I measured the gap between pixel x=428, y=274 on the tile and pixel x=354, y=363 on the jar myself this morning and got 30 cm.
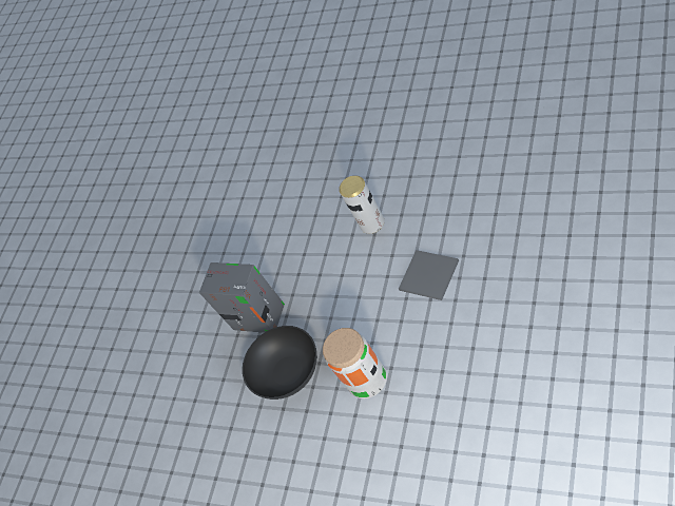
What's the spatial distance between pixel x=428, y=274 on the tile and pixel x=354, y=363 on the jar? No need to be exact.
30 cm

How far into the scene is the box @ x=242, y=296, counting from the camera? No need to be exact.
175 cm

